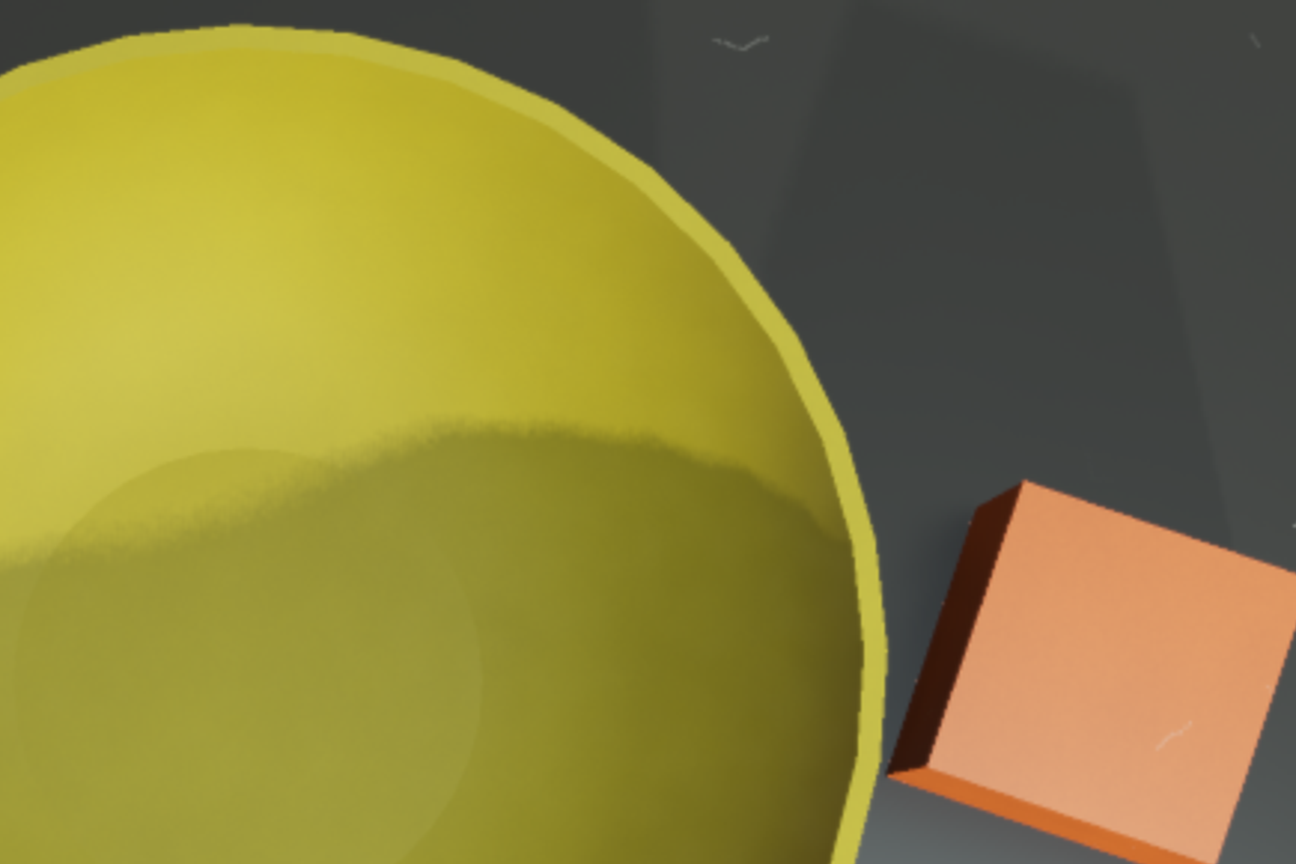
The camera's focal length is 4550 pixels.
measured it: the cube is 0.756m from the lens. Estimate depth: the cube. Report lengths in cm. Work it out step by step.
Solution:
Distance: about 75.6 cm (your figure)
Answer: 75.6 cm
